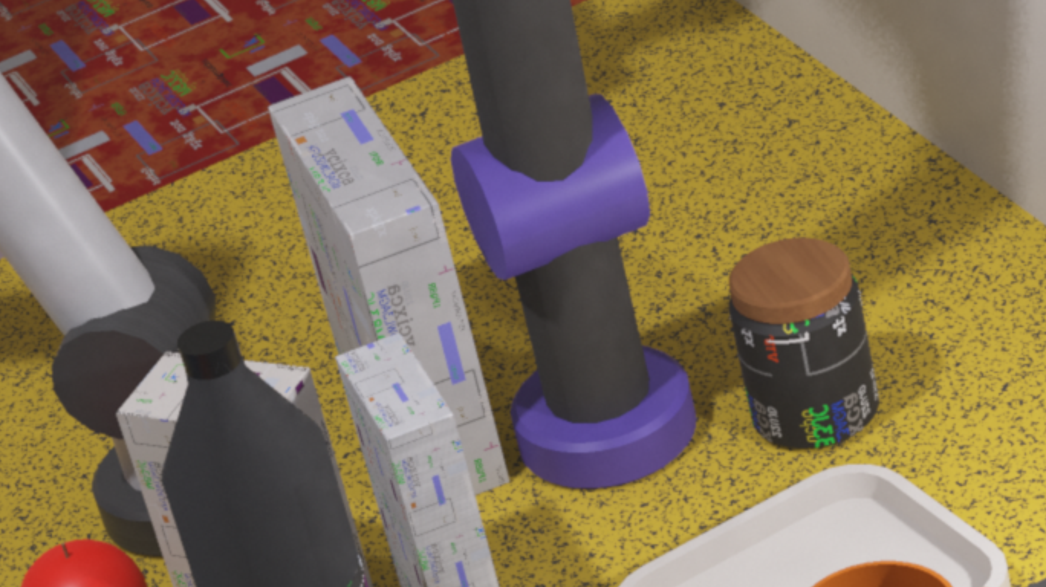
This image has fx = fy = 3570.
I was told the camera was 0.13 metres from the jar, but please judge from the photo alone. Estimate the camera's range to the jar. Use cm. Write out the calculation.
Real size ≈ 12.4 cm
Edges: (782, 241), (823, 446)
Size in pixels = sqrt((823 - 782)^2 + (446 - 241)^2) = 209 px
Distance from the camera = focal length * real size / size in pixels = 3570 * 12.4 / 209 = 211.8 cm
